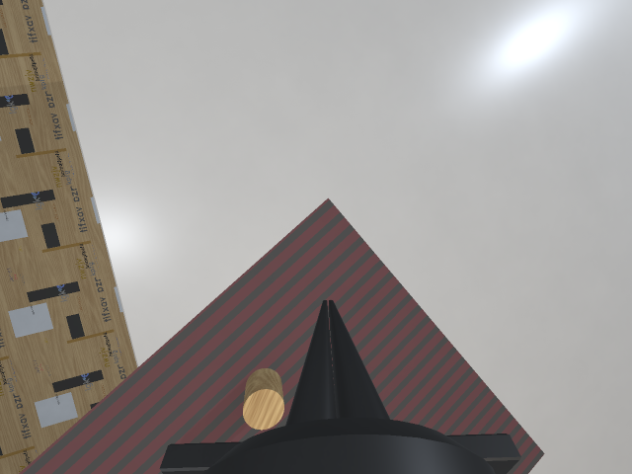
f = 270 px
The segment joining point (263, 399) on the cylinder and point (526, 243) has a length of 32.9 cm.
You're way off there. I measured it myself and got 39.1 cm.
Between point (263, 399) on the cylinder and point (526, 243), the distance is 39.1 cm.
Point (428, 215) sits 34.9 cm from the camera.
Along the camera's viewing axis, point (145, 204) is 28.8 cm out.
